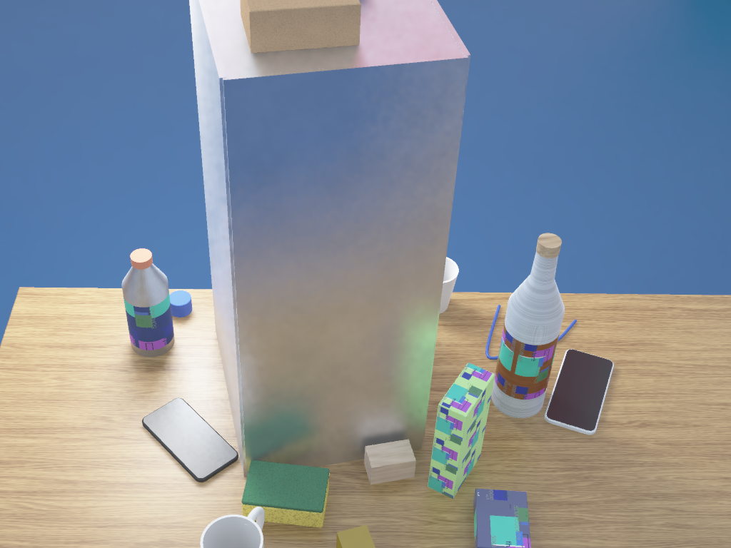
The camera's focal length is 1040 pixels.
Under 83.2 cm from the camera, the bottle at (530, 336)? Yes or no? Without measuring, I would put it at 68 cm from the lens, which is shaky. No.
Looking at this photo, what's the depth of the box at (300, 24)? 101.2 cm.
